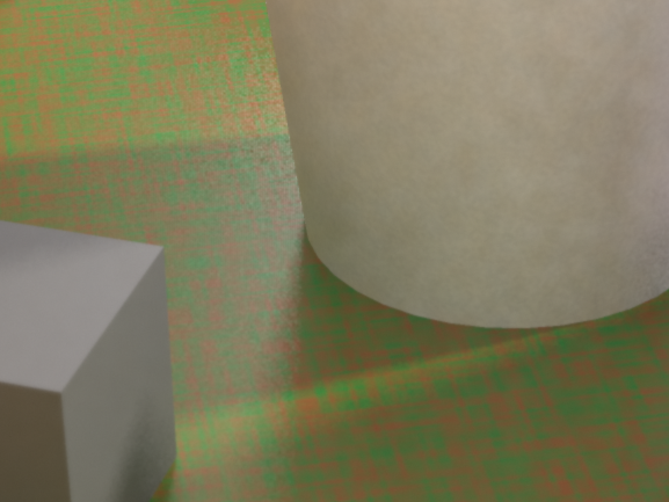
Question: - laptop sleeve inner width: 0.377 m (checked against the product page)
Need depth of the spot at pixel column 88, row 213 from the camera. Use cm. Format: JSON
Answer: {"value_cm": 35.9}

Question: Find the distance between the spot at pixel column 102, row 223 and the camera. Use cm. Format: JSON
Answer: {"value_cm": 35.7}

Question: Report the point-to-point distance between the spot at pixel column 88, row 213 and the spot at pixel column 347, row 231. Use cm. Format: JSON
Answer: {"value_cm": 4.4}

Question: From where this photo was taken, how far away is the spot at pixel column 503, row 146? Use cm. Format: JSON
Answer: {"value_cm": 31.4}

